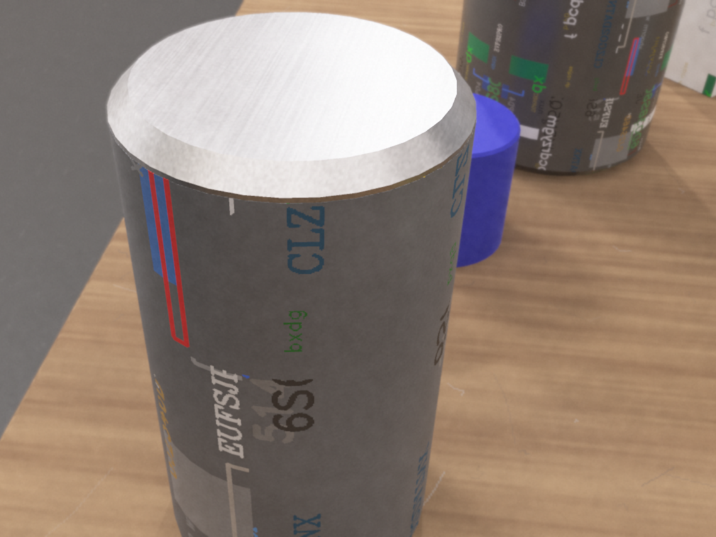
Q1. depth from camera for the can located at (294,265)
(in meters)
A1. Around 0.135 m.

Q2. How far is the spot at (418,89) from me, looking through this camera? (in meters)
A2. Around 0.147 m.

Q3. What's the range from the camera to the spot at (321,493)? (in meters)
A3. Around 0.173 m.

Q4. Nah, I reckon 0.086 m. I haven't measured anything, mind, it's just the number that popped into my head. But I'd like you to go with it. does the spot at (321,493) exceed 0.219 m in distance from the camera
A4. No.

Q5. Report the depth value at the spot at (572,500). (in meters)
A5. Around 0.228 m.

